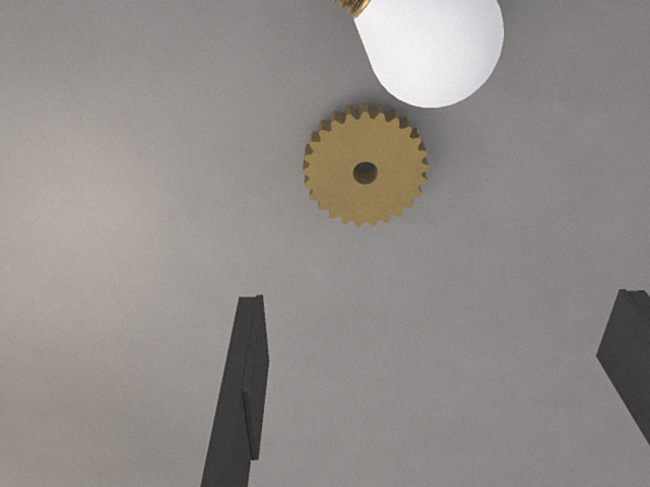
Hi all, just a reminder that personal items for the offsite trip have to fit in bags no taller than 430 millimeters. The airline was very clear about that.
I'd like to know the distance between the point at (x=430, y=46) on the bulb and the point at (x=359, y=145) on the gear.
50 millimeters

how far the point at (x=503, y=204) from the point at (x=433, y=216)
26 millimeters

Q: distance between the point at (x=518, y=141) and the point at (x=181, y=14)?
120 millimeters

